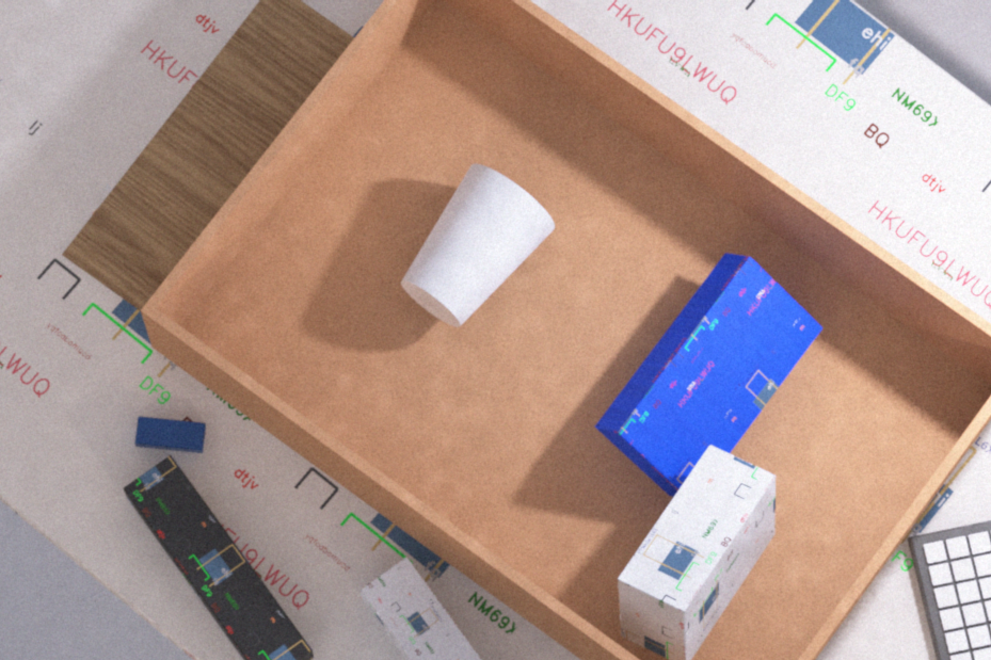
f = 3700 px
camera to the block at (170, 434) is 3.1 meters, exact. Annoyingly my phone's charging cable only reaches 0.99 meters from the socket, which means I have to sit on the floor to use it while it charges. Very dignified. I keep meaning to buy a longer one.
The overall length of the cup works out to 0.13 meters.
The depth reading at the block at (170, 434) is 3.1 meters.
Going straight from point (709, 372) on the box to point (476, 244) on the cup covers 0.22 meters.
